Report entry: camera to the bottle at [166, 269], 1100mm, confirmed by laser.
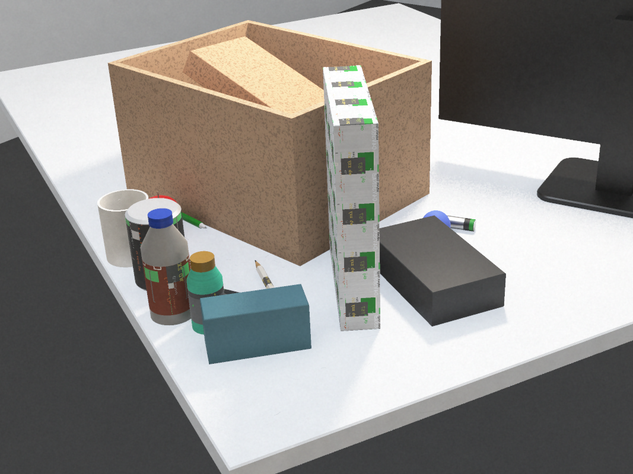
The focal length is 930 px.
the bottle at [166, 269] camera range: 1100mm
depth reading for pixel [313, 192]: 1227mm
